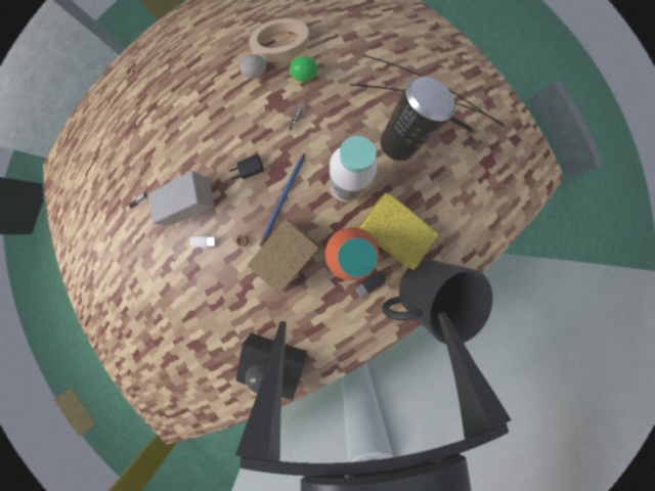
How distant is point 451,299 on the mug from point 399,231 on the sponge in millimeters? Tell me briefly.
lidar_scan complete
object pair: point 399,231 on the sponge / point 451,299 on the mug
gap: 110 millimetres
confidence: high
Straight line: 110 millimetres.
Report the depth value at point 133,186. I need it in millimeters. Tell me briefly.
It's 255 millimetres away.
